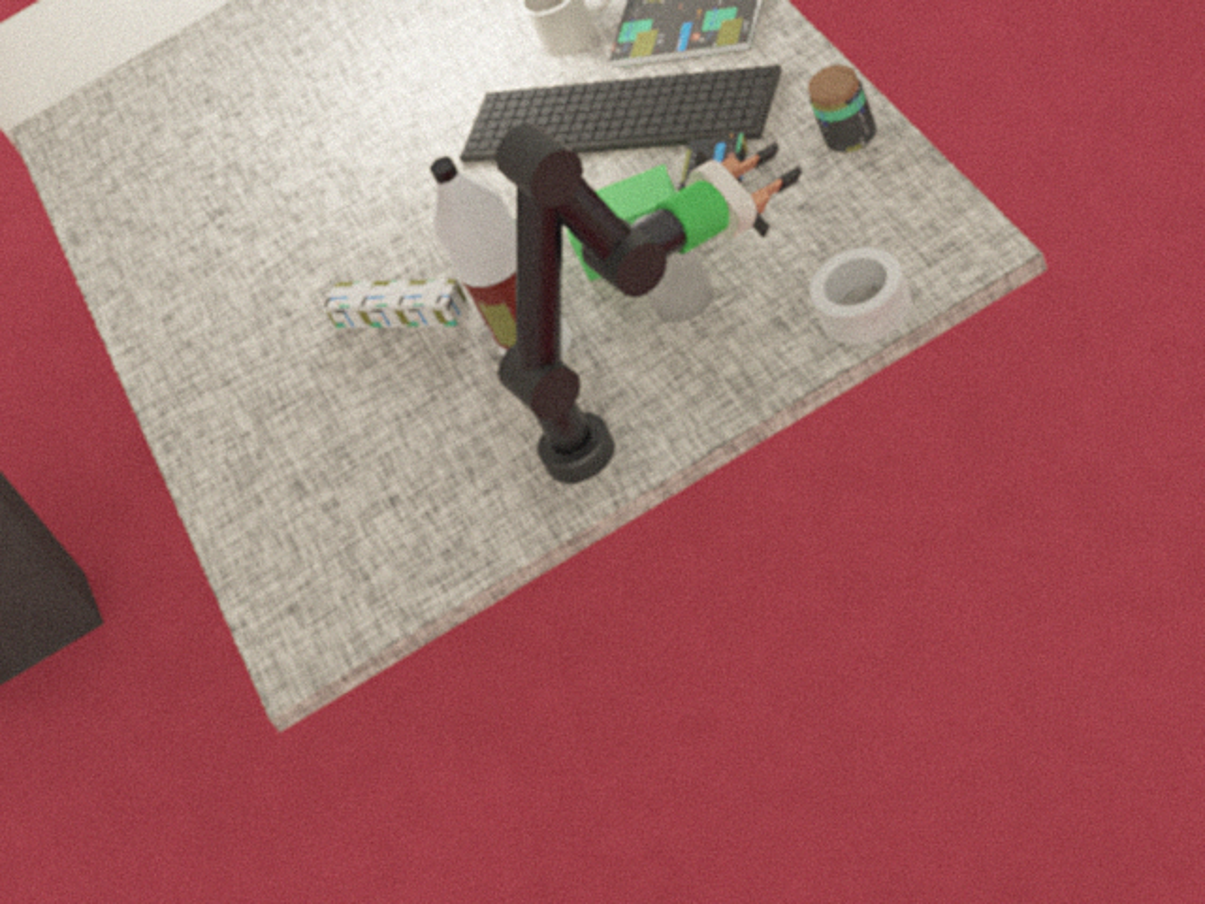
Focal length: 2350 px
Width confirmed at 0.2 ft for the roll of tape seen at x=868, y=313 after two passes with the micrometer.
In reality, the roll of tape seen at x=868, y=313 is 0.2 ft wide.
